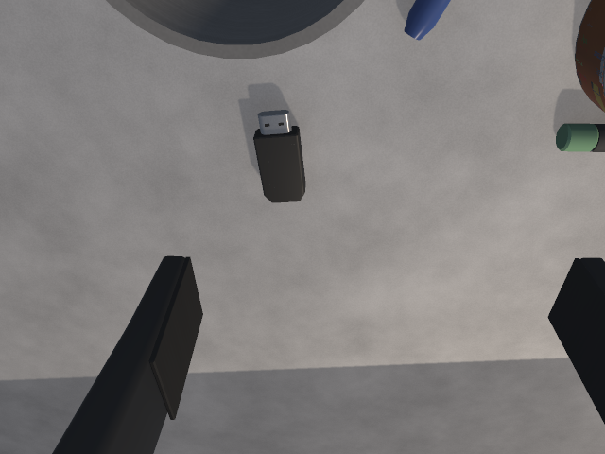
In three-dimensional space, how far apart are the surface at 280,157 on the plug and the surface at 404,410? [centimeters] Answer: 26 cm.
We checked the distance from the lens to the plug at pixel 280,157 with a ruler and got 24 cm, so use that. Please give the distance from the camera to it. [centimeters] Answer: 24 cm.
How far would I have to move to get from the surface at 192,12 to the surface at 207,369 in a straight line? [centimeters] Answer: 32 cm.
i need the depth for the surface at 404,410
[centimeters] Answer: 40 cm.
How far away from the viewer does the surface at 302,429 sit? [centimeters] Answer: 43 cm.
